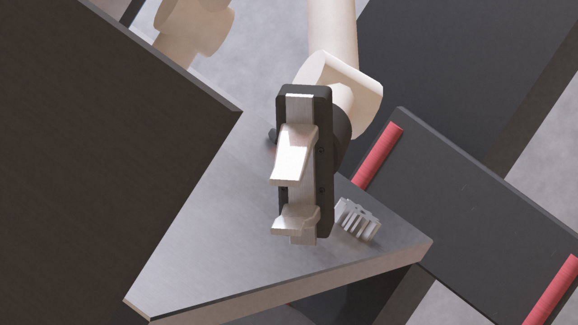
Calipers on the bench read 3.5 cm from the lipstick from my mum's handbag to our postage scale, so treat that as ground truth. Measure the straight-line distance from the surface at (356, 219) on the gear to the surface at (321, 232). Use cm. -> 40 centimeters
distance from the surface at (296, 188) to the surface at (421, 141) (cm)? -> 164.1 centimeters
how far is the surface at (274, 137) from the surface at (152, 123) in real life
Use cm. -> 92.8 centimeters
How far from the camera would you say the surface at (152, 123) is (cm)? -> 108.9 centimeters
